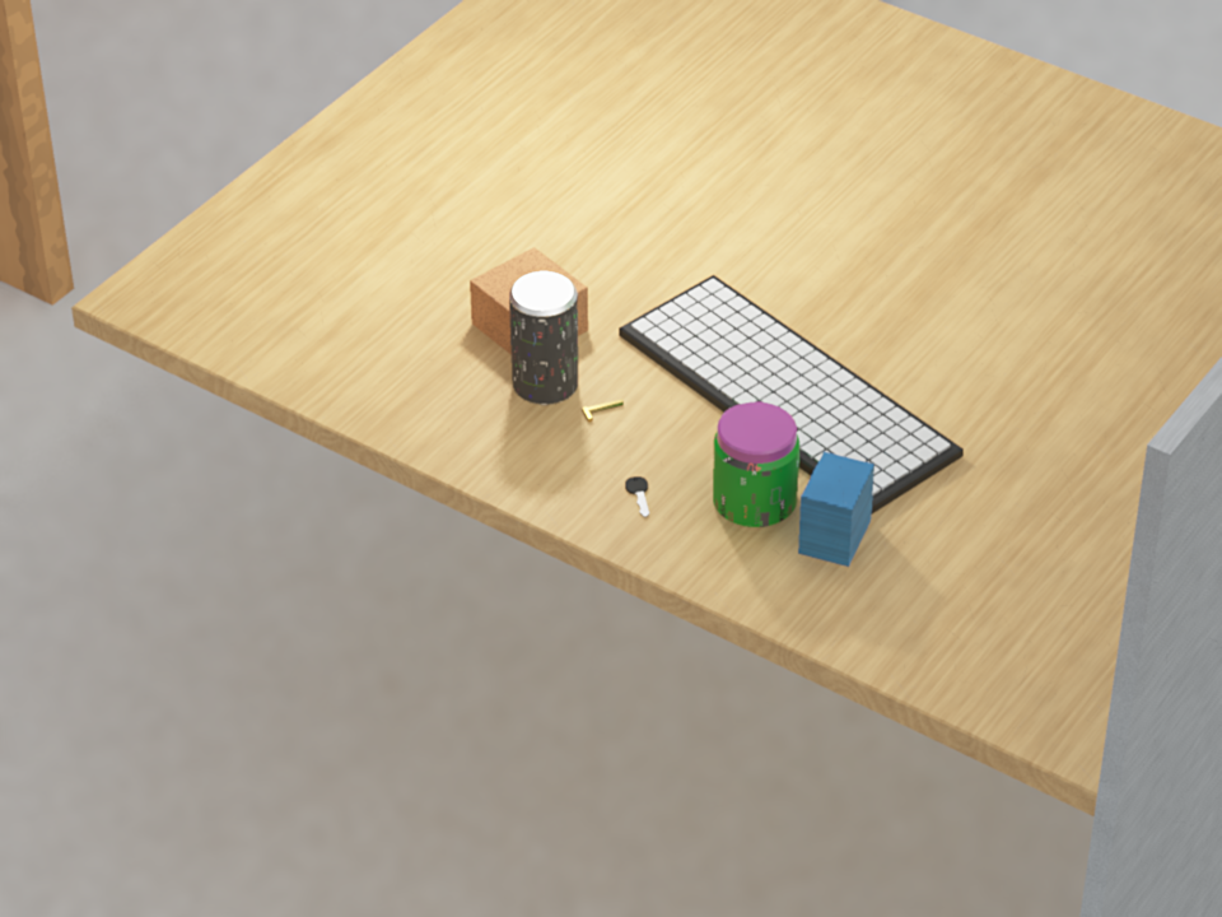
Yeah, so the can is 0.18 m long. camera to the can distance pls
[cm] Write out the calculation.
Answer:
True size: about 18.0 cm, as given
Edges: (542, 273), (545, 404)
Apparent size = sqrt((545 - 542)^2 + (404 - 273)^2) = 131 px
Focal length: about 3200 px
Distance from the camera = focal length * true size / apparent size = 3200 * 18.0 / 131 = 439.7 cm
